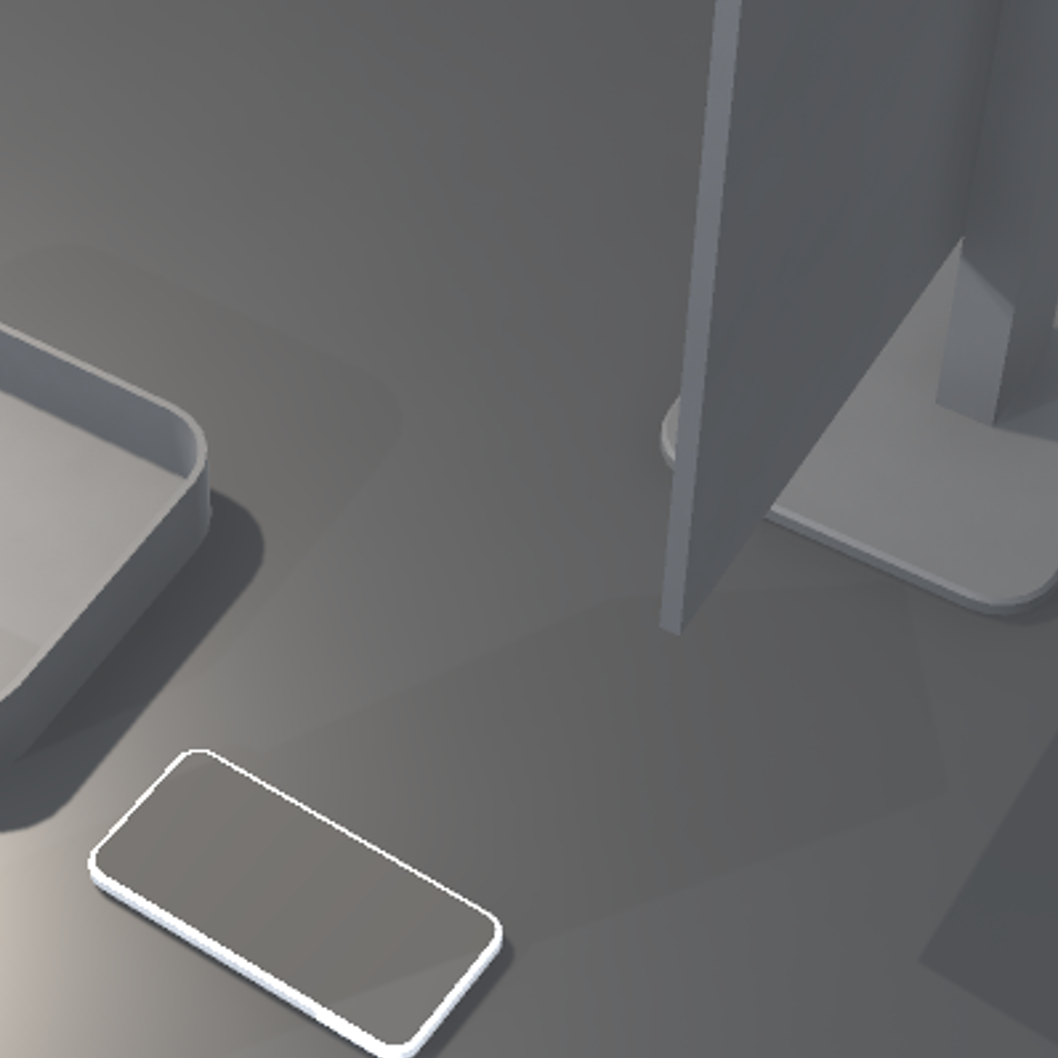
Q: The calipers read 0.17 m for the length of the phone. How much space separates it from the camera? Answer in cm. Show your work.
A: Physical size = 17.0 cm (your figure)
Endpoints: (137, 805), (457, 999)
Size in pixels = √((457 - 137)² + (999 - 805)²) = 374 px
Focal length ≈ 3640 px
Depth = focal length × physical size / size in pixels = 3640 × 17.0 / 374 = 165.5 cm
